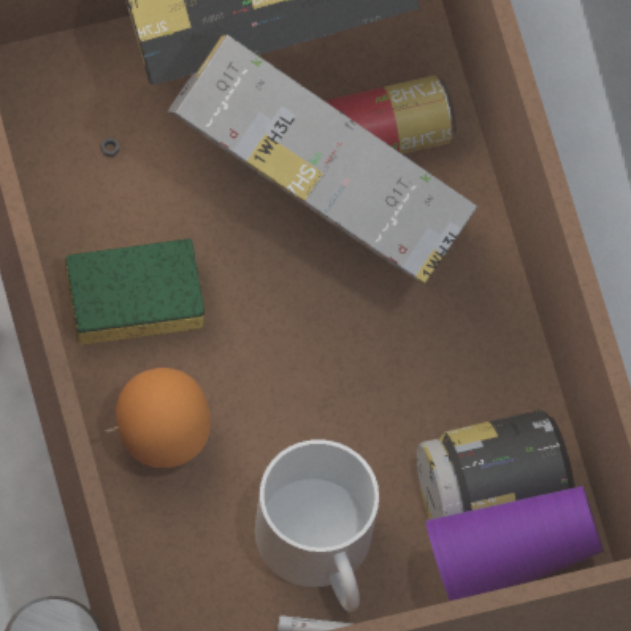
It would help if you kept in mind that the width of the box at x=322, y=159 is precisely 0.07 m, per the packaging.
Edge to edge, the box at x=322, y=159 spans 0.07 m.
